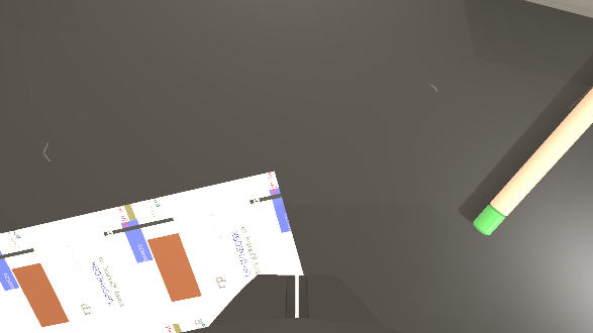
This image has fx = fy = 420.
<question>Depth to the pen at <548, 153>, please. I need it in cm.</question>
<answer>16.9 centimeters</answer>
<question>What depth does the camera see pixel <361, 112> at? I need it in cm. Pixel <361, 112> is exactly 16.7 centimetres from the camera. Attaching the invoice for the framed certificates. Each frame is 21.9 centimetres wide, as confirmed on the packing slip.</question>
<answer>16.7 centimeters</answer>
